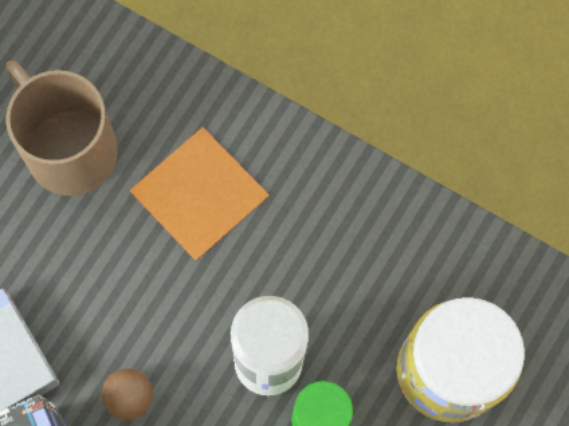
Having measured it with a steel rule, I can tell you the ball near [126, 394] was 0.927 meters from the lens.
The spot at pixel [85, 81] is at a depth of 0.954 meters.
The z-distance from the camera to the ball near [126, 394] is 0.927 meters.
